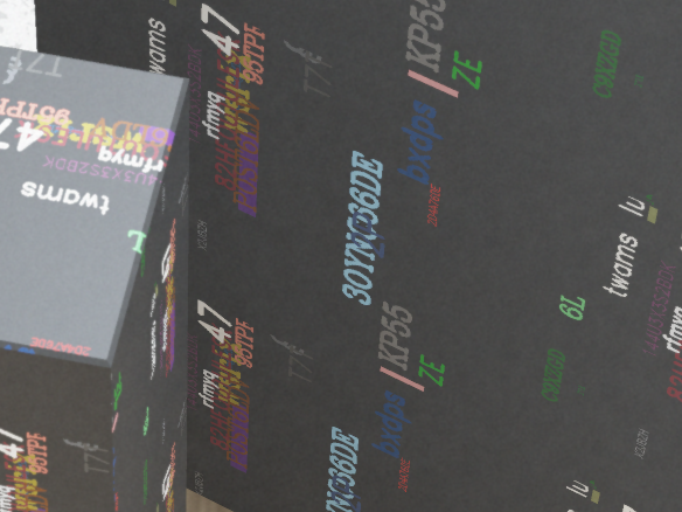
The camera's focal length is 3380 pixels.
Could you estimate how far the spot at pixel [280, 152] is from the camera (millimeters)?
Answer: around 687 millimetres
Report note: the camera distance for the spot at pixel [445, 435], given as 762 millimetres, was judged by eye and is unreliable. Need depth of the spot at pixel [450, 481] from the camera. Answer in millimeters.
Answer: around 752 millimetres
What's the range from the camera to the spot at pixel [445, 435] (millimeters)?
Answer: around 738 millimetres
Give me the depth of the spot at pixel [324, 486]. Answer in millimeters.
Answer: around 783 millimetres
